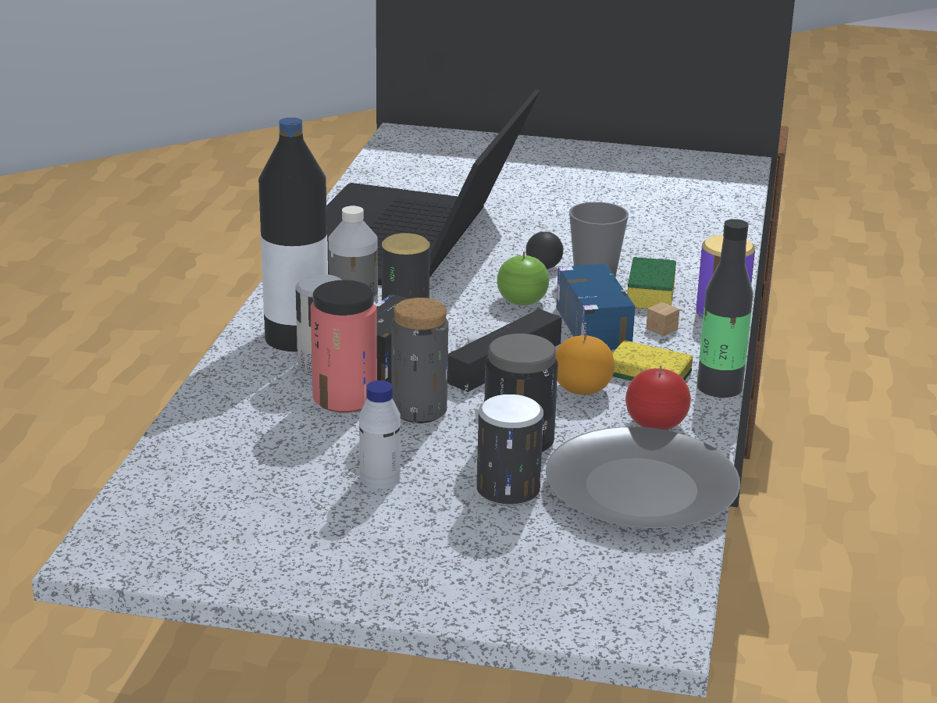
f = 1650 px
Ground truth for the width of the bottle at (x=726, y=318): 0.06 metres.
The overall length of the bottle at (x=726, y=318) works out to 0.24 metres.
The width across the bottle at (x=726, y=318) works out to 0.06 metres.
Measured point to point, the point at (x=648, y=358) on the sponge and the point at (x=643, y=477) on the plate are 0.27 metres apart.
